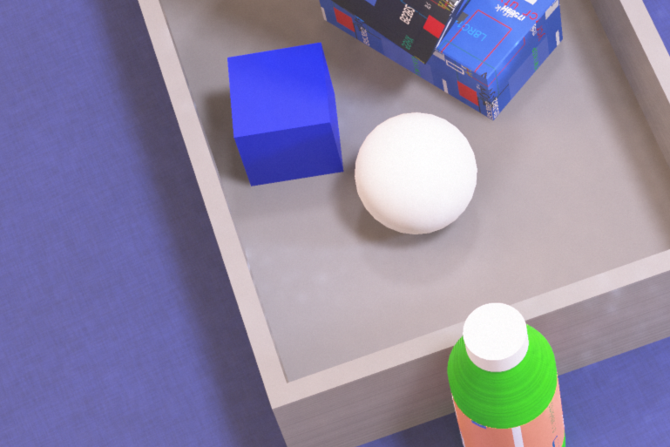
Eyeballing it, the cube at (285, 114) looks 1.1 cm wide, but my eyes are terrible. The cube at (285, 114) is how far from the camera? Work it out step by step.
Actual size: about 5.8 cm
Edge pixels: (232, 122), (335, 106)
Apparent size = sqrt((335 - 232)^2 + (122 - 106)^2) = 104 px
Focal length: about 2180 px
Distance from the camera = focal length * actual size / apparent size = 2180 * 5.8 / 104 = 121.6 cm
